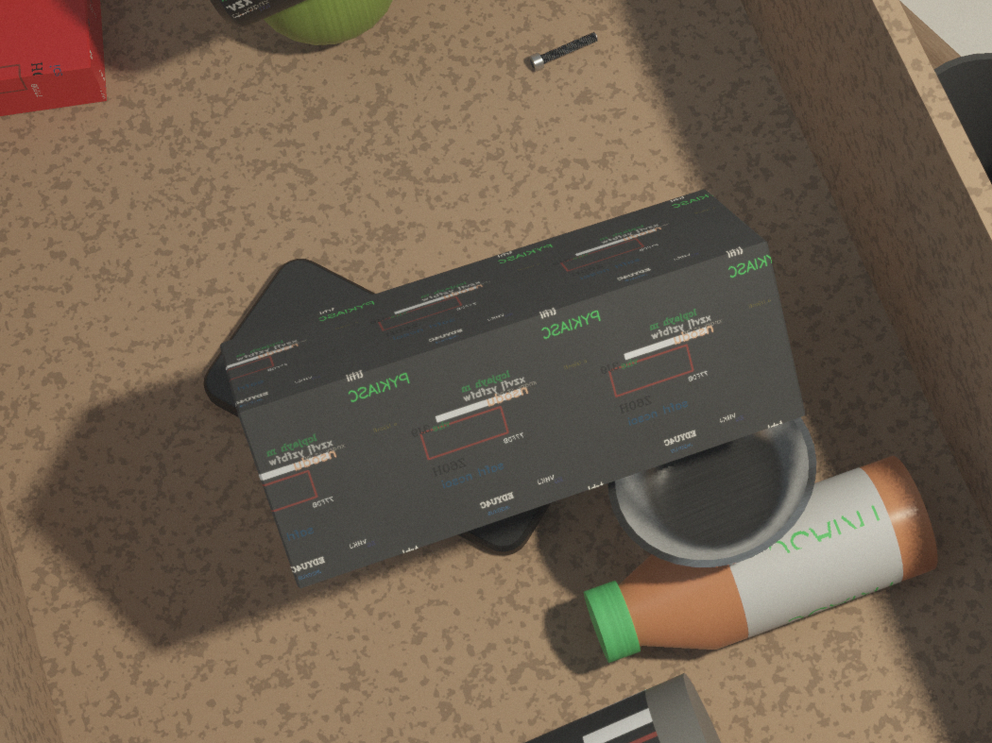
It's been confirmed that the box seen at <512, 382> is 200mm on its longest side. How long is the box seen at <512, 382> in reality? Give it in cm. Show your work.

Actual size = 20.0 cm (from the question)
So the length is 20.0 cm.
